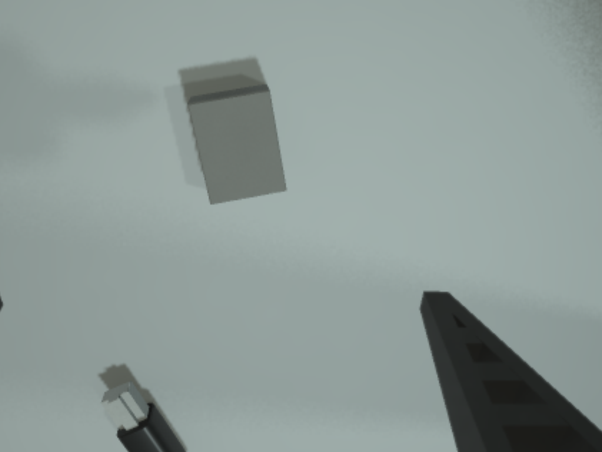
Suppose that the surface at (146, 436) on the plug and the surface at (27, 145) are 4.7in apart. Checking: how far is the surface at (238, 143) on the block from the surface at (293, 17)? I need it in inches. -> approx. 1.8in
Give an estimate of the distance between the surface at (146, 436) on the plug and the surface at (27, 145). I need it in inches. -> 4.7in
